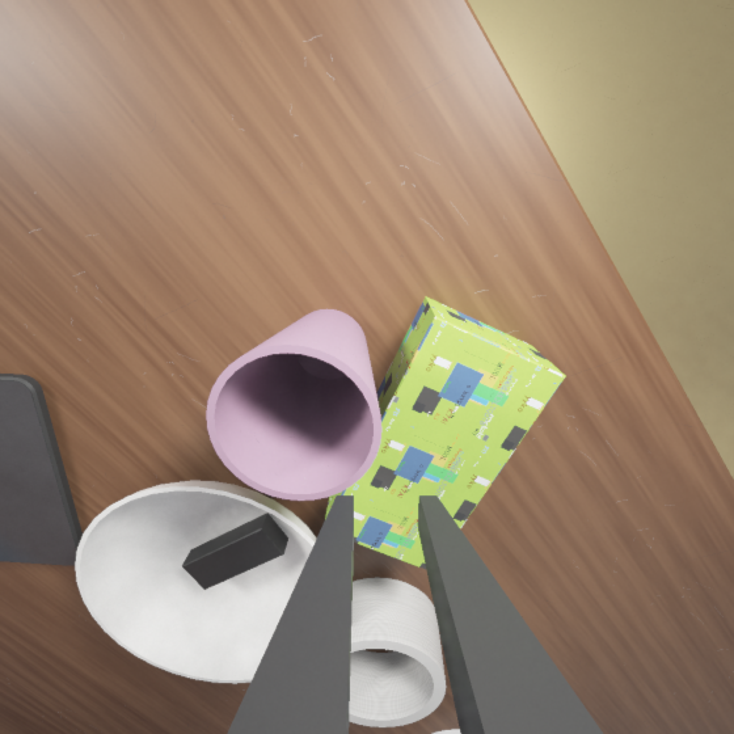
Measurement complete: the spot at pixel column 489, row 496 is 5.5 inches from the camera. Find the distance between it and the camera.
5.5 inches

